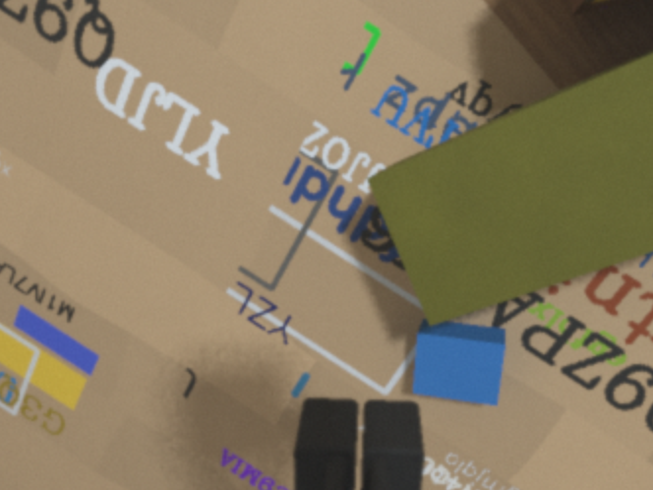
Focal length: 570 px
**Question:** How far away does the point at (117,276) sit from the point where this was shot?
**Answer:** I'd say 10.4 inches.

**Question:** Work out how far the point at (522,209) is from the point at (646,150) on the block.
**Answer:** It's about 1.4 inches.

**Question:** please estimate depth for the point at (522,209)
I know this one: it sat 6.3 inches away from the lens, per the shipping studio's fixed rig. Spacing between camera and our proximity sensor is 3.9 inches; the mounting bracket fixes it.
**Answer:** It's 6.3 inches away.

